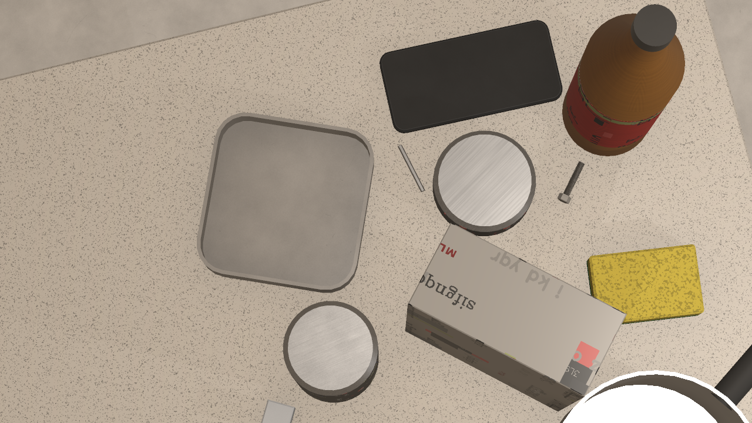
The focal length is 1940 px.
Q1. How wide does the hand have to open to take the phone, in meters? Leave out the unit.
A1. 0.07

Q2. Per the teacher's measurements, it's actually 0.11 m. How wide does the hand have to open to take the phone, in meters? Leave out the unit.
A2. 0.11

